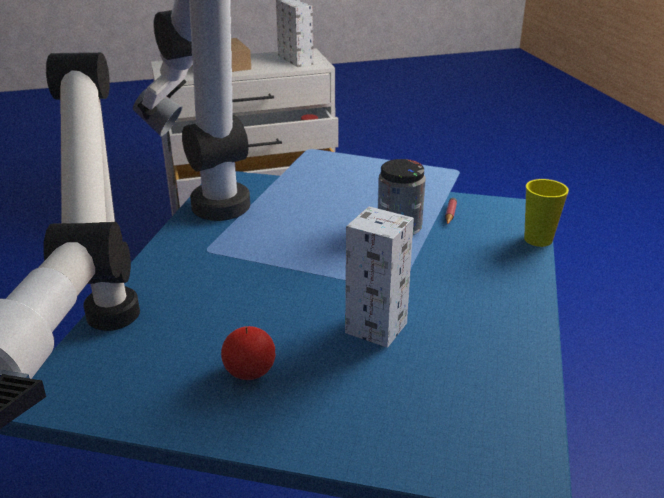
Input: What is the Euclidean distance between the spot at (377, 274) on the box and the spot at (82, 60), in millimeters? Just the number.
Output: 496
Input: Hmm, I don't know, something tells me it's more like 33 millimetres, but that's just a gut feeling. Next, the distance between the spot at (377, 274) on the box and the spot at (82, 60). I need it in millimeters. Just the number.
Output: 496
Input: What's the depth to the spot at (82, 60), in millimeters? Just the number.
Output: 950
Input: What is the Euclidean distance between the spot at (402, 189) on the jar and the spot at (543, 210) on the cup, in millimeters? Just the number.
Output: 251
